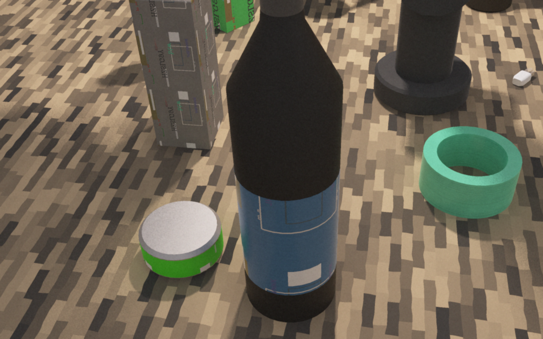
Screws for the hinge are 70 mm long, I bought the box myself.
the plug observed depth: 865 mm
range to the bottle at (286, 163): 456 mm
